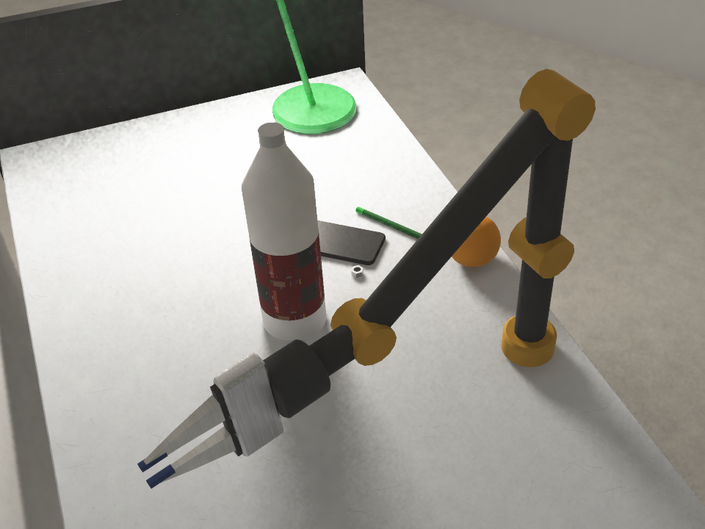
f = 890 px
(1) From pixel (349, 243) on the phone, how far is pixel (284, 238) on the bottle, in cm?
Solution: Close to 26.5 centimeters.
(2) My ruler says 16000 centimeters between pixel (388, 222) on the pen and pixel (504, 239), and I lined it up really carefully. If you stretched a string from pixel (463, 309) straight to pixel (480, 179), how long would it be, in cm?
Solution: Approximately 33.7 centimeters.
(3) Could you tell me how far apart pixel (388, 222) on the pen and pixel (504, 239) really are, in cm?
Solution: It looks closer to 146.4 centimeters, so I'd double-check that 16000 centimeters.
